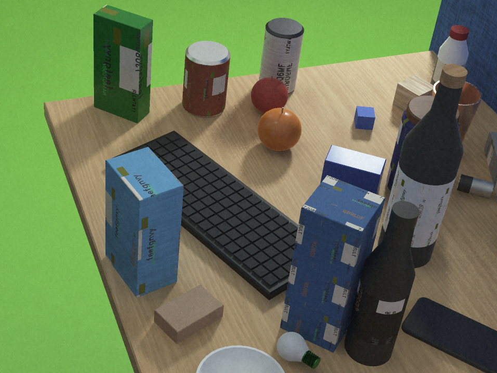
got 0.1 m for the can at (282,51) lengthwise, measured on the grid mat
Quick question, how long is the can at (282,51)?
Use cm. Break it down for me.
Actual size ≈ 10.0 cm (as stated)
So the length is 10.0 cm.
